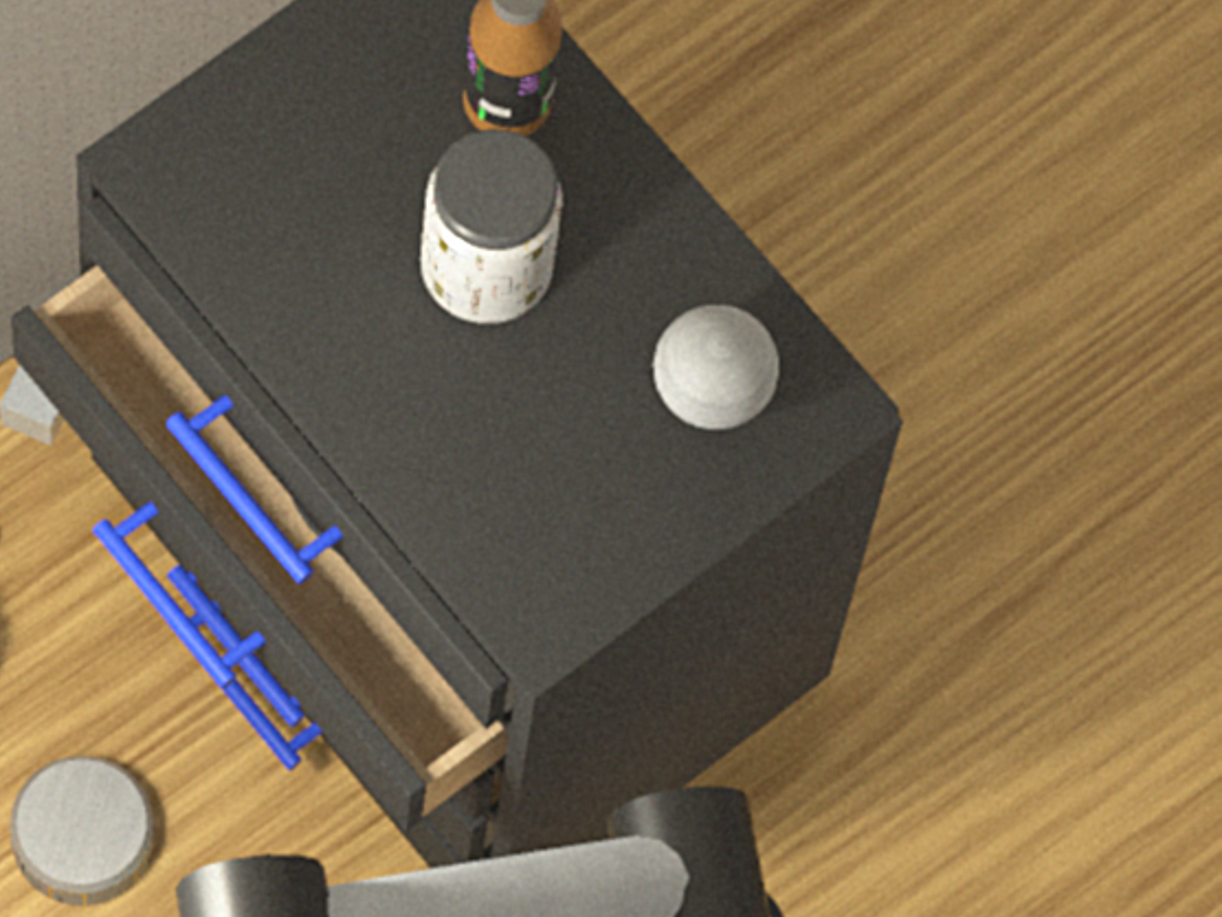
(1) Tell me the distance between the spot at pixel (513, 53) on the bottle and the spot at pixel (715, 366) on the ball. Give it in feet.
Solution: 0.7 feet
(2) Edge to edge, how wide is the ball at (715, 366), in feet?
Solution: 0.2 feet
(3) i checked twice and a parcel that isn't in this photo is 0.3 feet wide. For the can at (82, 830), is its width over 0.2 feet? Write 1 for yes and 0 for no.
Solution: 1
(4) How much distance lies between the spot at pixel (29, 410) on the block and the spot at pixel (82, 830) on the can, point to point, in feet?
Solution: 0.9 feet
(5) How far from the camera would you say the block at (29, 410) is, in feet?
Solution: 12.9 feet
